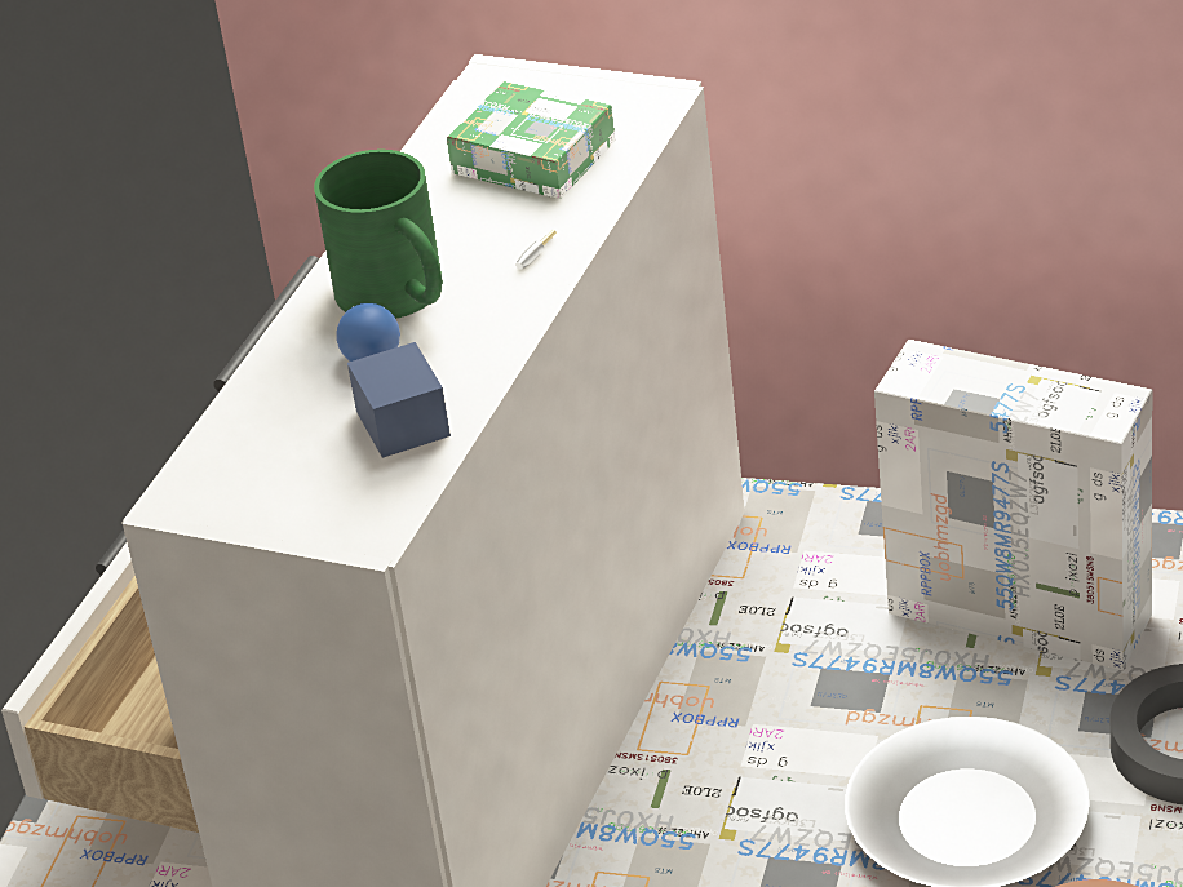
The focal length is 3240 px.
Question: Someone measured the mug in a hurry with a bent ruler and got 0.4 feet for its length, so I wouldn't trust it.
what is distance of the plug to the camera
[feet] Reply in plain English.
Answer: About 6.6 feet from the camera.

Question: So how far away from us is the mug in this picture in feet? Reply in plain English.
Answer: Close to 6.4 feet.

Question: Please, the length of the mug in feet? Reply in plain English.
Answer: 0.3 feet end to end.

